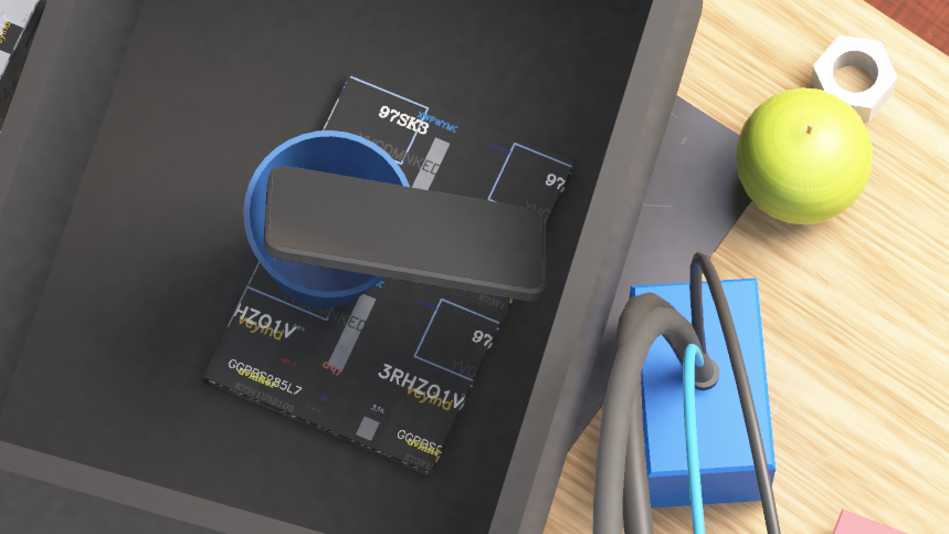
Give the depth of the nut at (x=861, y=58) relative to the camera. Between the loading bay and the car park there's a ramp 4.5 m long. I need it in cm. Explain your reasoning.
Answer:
Real size ≈ 4.2 cm
Edges: (826, 51), (891, 94)
Size in the image = √((891 - 826)² + (94 - 51)²) = 78 px
Focal length ≈ 4550 px
Depth = focal length × real size / size in the image = 4550 × 4.2 / 78 = 245.0 cm
